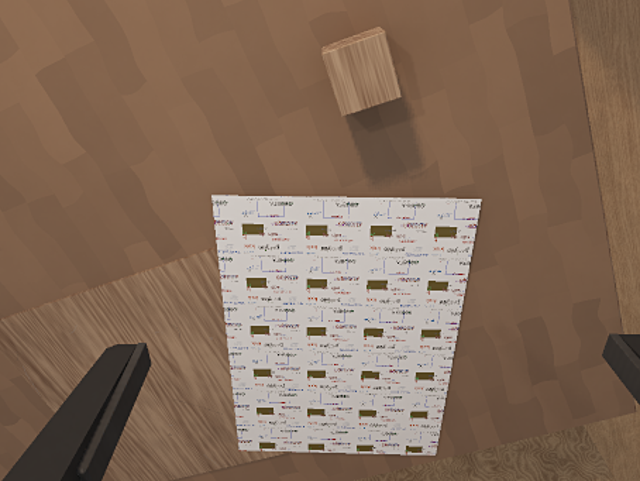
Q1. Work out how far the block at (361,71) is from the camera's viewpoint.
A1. Around 27.7 centimetres.

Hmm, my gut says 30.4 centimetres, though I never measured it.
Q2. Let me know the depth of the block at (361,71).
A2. Around 27.7 centimetres.

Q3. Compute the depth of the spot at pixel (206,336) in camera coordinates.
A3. Around 42.8 centimetres.

